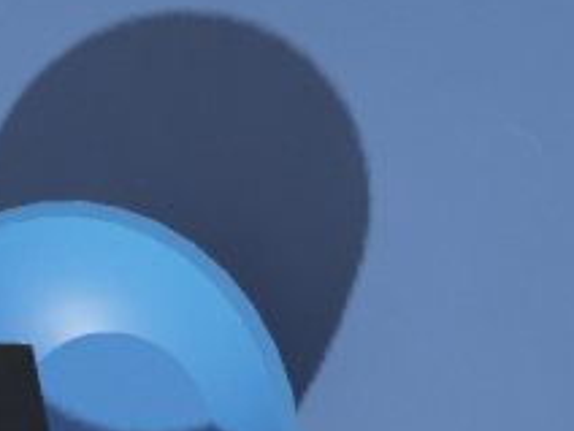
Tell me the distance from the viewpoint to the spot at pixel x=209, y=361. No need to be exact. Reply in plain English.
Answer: The depth is 17 cm.
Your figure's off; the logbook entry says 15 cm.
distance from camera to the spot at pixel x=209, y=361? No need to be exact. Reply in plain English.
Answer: That's 15 cm.
